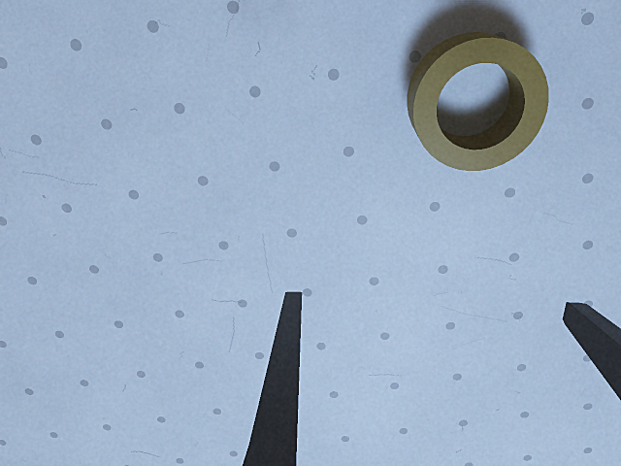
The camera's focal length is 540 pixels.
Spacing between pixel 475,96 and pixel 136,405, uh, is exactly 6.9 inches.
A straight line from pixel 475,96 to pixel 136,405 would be 6.9 inches long.
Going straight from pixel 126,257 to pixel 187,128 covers 2.1 inches.
